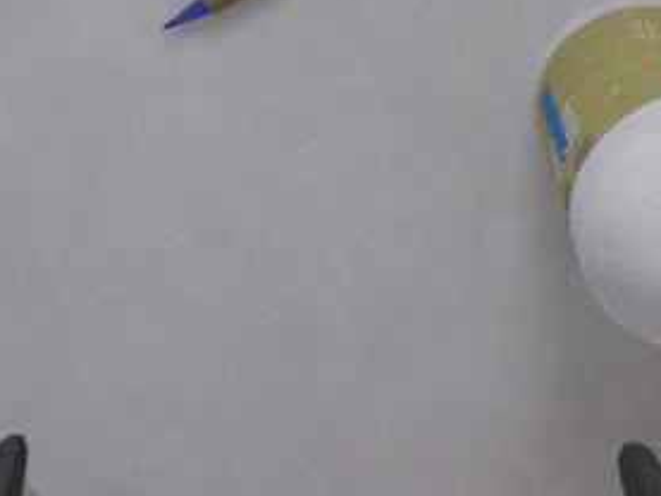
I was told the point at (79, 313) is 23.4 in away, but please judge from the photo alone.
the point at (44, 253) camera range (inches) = 16.4
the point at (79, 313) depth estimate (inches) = 16.9
